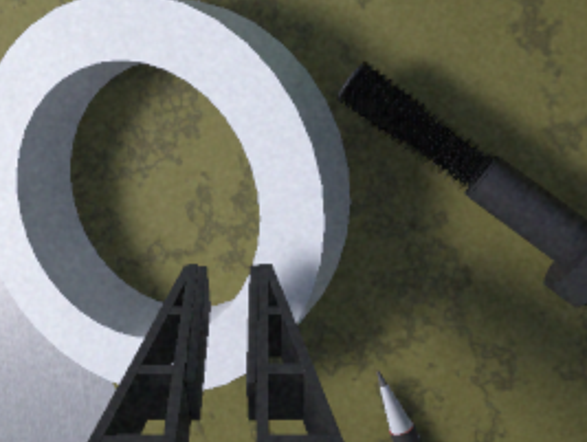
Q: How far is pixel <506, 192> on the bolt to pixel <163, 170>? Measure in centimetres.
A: Approximately 9.9cm
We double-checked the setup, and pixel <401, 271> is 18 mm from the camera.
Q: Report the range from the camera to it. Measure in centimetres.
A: Roughly 17.5cm. The 18 mm figure must have the wrong number or unit.
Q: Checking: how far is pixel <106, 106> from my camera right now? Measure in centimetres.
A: Approximately 19.3cm
